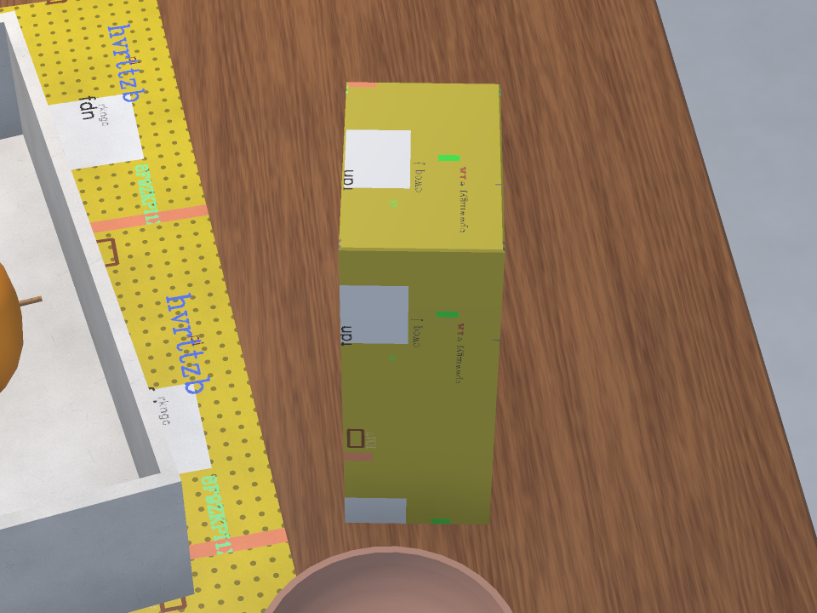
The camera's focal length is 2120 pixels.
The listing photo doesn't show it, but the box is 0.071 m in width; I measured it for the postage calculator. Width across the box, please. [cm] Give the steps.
True size ≈ 7.1 cm, as given
There's nothing to calculate: the width is 7.1 cm.
